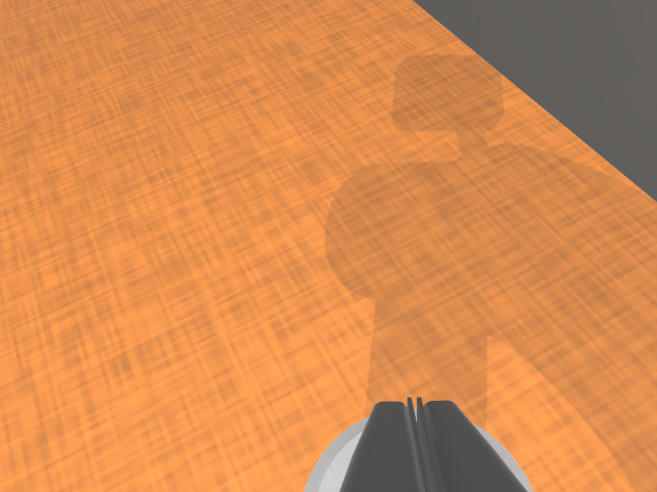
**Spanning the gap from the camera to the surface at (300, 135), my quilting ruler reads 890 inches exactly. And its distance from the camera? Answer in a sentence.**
About 15.7 inches, going by the photo. Is 890 inches a typo?

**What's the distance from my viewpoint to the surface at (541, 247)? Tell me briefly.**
Around 12.8 inches.

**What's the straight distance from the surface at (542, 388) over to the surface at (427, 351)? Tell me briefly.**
Close to 2.2 inches.

